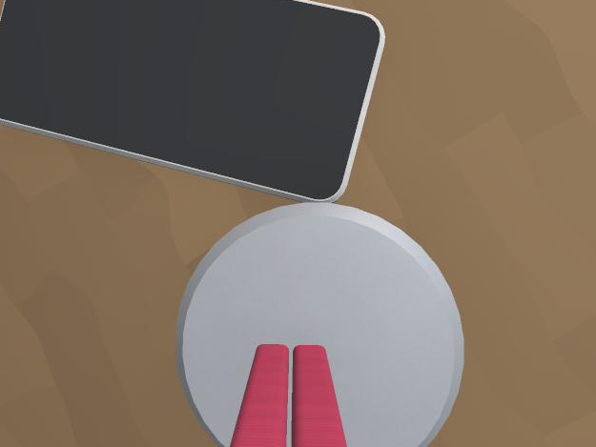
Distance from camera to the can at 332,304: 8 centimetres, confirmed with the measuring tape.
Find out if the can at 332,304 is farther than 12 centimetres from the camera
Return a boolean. false
